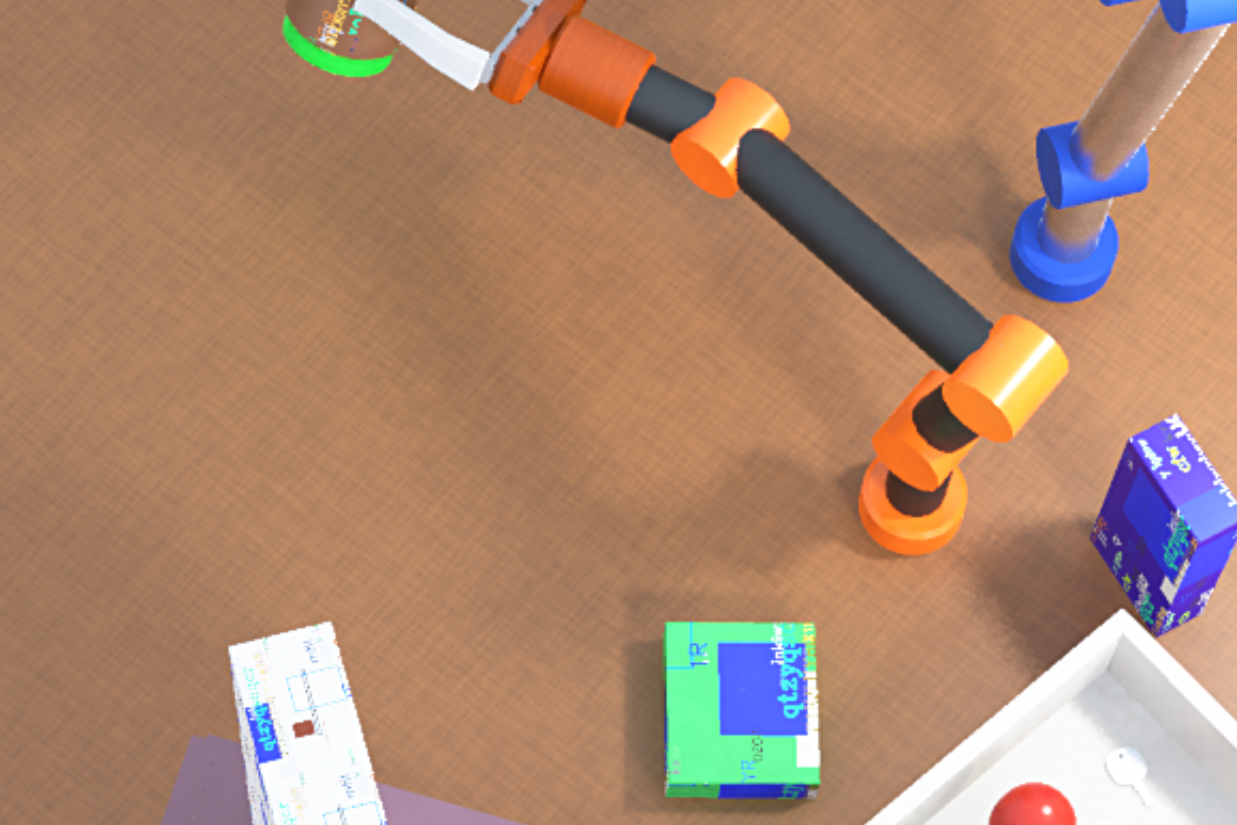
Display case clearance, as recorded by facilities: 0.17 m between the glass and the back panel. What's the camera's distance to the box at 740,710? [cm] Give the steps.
Real size ≈ 10.4 cm
Endpoints: (665, 710), (817, 710)
Apparent size = 817 - 665 = 152 px
Focal length ≈ 3850 px
Depth = focal length * real size / apparent size = 3850 * 10.4 / 152 = 263.4 cm
